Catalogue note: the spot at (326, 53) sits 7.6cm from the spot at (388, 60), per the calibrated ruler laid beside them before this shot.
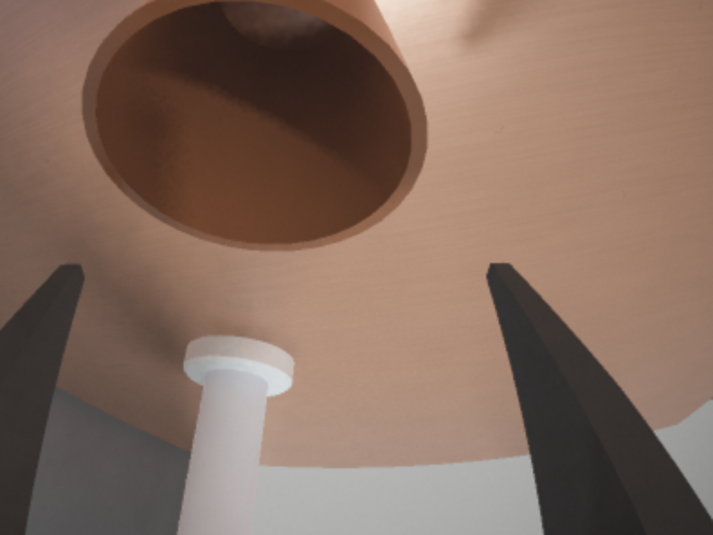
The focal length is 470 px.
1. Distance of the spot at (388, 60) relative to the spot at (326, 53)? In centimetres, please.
7.6
